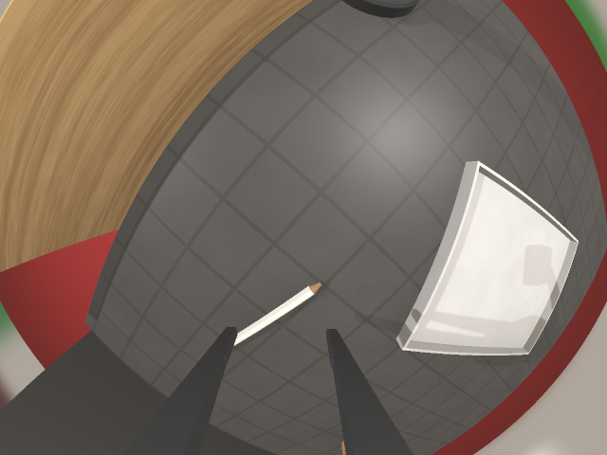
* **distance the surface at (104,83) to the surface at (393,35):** 31.2 cm.
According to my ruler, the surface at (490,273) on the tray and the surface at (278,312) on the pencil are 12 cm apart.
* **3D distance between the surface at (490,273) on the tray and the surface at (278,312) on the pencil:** 12 cm.
